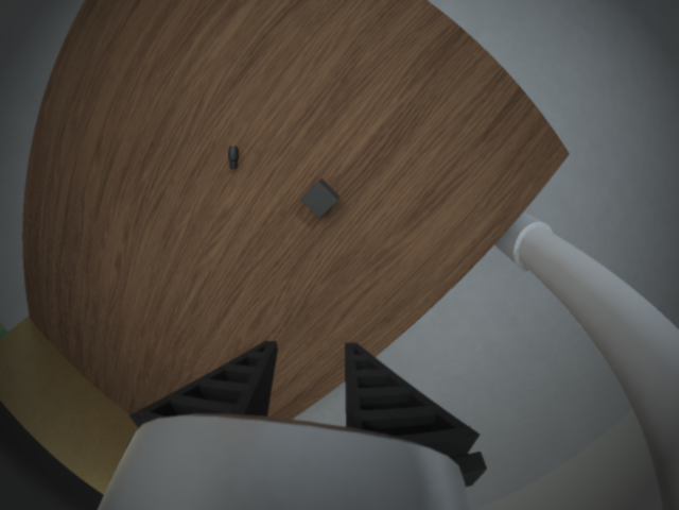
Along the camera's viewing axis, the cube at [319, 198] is 37.2 cm out.
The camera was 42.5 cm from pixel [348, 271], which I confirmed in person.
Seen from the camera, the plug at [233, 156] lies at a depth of 35.1 cm.
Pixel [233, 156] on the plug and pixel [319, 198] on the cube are 13.5 cm apart.
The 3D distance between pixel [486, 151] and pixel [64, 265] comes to 92.3 cm.
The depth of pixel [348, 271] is 42.5 cm.
